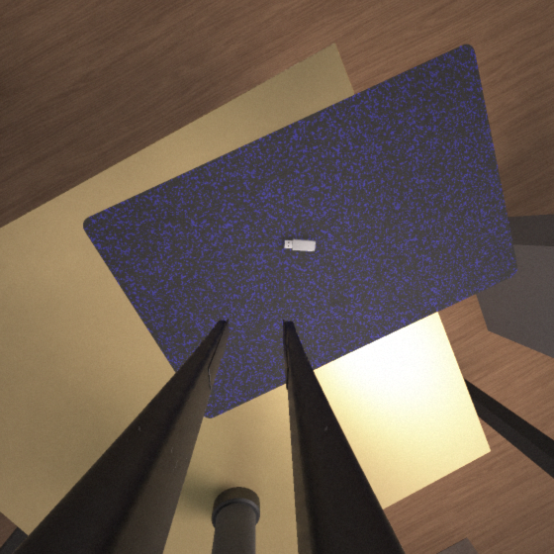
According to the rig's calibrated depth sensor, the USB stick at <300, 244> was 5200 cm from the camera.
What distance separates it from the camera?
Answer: Roughly 33.9 cm. The 5200 cm figure must have the wrong number or unit.
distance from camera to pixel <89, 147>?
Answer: 96.2 cm.
